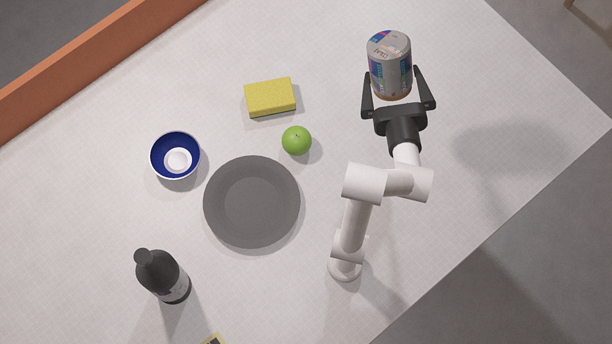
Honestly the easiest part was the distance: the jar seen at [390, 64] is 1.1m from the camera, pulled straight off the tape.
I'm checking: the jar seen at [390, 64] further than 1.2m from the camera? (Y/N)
N

